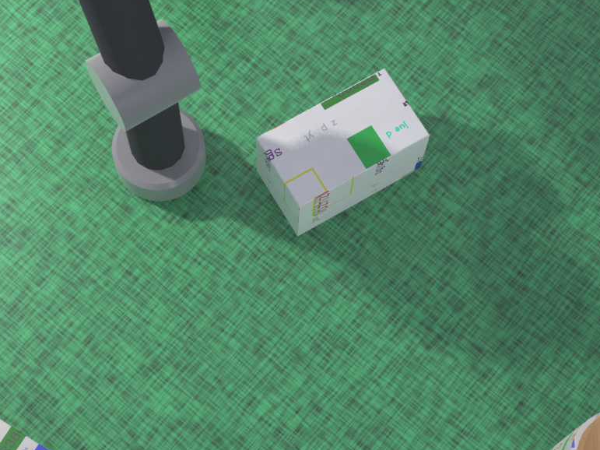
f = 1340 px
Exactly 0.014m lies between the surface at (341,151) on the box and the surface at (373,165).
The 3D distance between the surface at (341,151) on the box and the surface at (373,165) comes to 0.014m.
